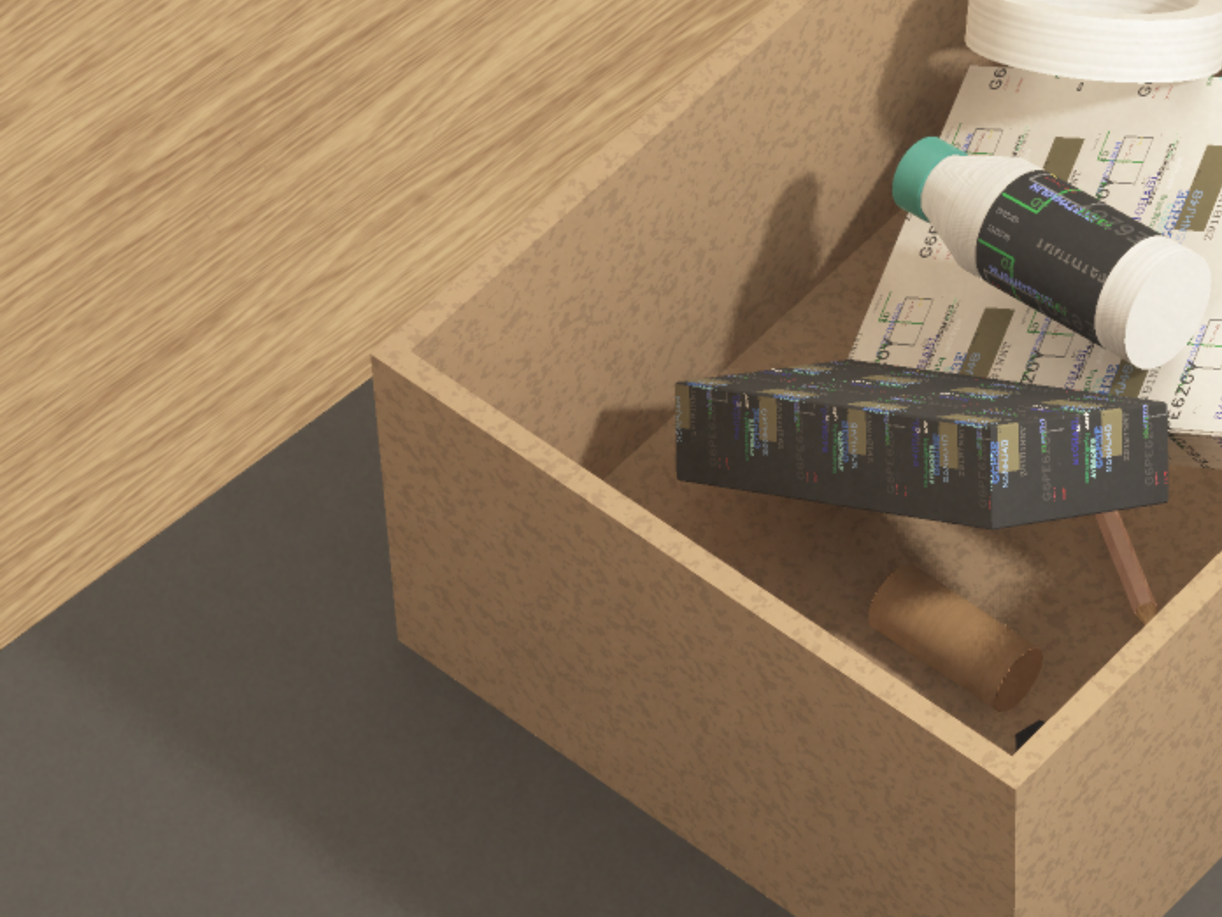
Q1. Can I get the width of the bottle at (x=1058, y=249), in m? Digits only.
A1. 0.05

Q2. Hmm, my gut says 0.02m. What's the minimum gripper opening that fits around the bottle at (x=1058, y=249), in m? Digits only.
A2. 0.05

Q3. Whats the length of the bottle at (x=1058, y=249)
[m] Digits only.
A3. 0.13

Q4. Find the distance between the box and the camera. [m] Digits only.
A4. 2.64

